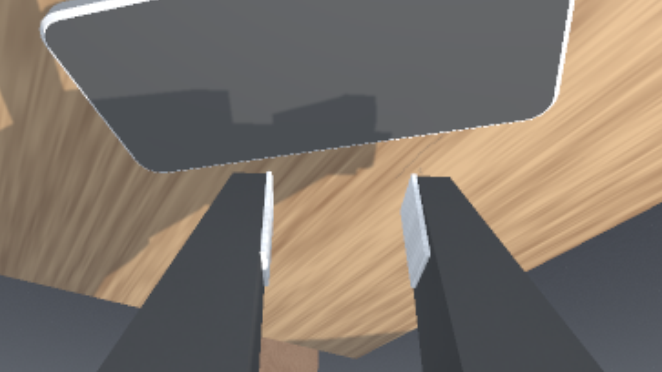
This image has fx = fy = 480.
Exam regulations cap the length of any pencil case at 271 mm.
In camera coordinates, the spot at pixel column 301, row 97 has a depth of 150 mm.
